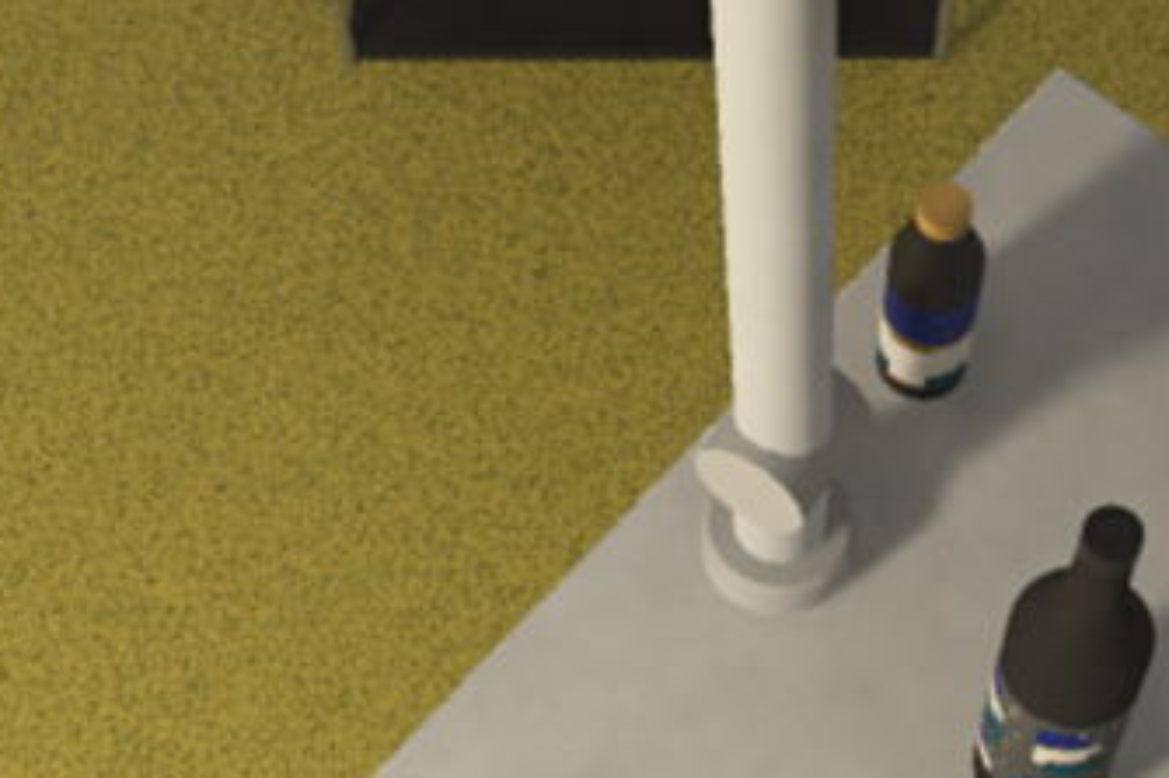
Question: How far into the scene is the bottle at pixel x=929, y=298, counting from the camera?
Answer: 1.56 m

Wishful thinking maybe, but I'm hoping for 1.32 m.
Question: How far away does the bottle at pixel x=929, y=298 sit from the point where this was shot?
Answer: 1.56 m

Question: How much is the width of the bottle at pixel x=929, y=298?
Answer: 0.05 m

